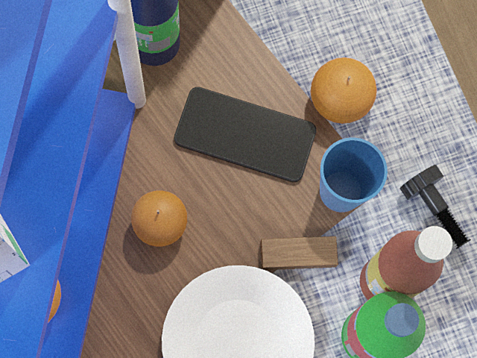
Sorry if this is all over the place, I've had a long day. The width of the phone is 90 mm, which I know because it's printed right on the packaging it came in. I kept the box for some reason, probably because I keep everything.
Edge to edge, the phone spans 90 mm.
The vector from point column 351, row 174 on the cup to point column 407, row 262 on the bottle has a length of 263 mm.
